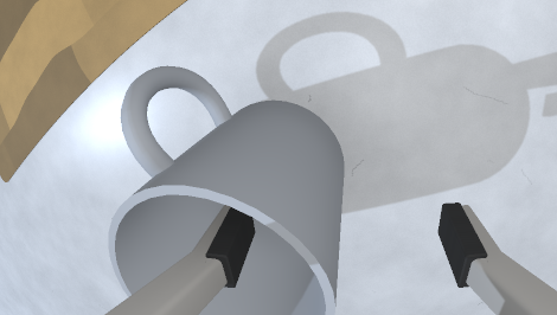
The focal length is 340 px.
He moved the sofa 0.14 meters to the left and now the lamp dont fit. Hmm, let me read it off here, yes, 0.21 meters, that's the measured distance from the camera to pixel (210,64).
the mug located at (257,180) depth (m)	0.11
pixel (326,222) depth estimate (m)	0.12
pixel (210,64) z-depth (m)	0.21
